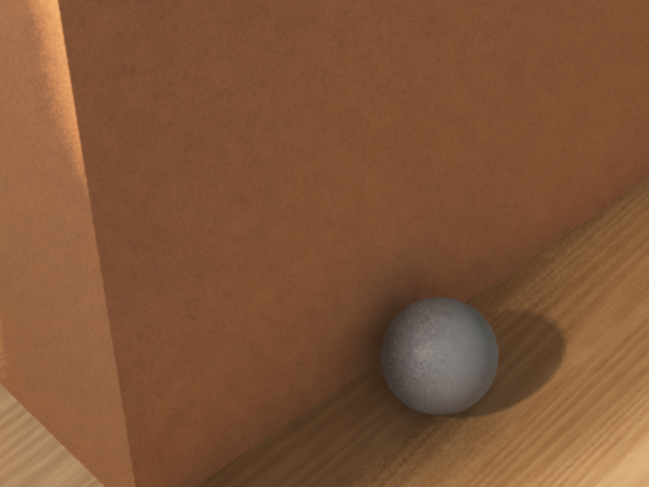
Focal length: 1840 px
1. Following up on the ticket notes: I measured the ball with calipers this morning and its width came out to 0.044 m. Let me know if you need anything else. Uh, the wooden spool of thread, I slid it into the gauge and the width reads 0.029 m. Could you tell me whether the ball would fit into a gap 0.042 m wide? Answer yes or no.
No
